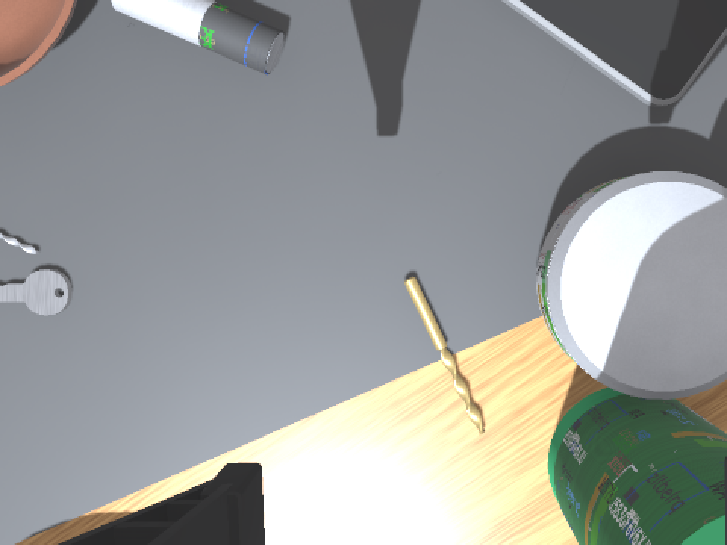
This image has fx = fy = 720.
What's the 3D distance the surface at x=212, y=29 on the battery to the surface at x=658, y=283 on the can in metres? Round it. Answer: 0.19
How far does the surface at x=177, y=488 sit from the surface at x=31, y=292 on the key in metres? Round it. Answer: 0.1
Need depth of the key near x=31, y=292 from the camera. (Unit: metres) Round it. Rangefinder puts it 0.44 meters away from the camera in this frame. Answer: 0.44
